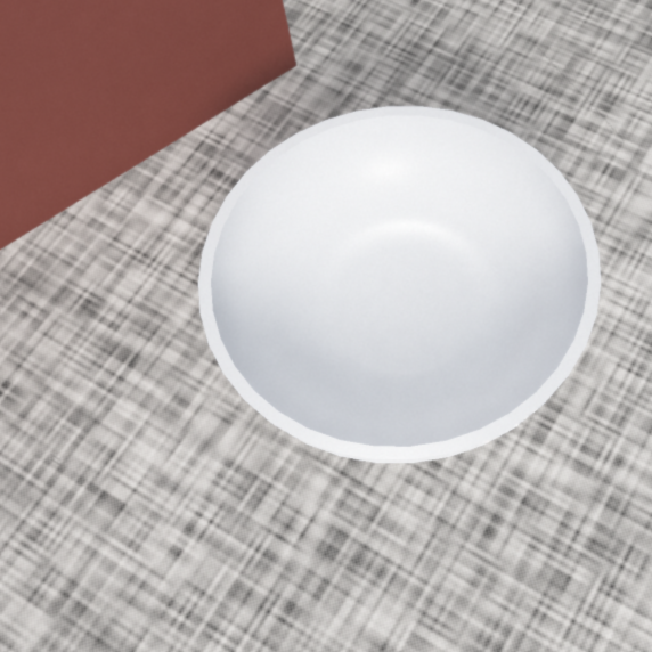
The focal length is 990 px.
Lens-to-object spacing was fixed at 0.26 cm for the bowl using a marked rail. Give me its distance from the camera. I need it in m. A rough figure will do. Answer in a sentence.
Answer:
About 0.26 meters, going by the photo. Is 0.26 cm a typo?
